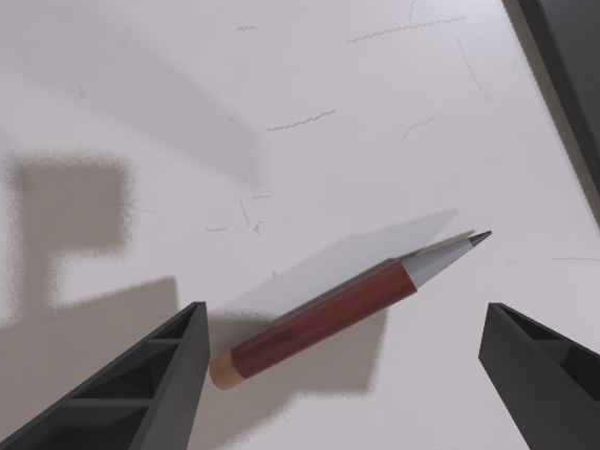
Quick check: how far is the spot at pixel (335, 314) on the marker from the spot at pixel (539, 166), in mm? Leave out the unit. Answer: 86
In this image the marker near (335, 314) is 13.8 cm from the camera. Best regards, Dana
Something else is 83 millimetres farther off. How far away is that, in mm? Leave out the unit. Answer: 221
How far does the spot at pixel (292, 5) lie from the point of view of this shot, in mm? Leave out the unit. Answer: 117
